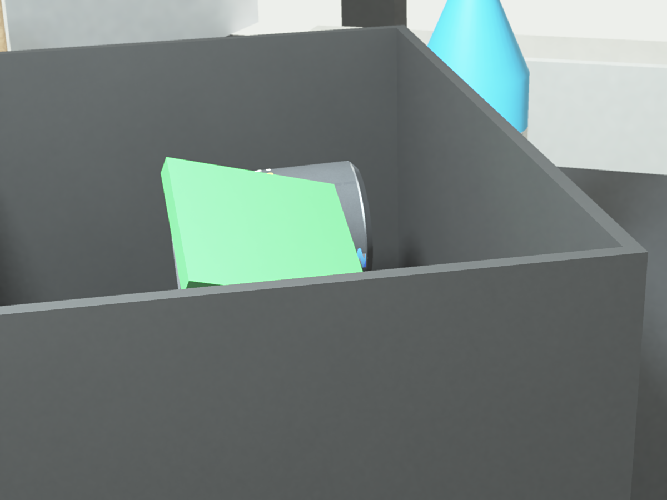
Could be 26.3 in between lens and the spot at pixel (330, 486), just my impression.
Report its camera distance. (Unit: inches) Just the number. 19.4
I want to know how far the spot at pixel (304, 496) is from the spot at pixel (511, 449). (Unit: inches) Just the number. 3.2
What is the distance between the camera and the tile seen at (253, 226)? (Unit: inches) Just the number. 23.8
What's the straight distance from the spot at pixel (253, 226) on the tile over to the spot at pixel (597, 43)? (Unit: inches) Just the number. 63.9
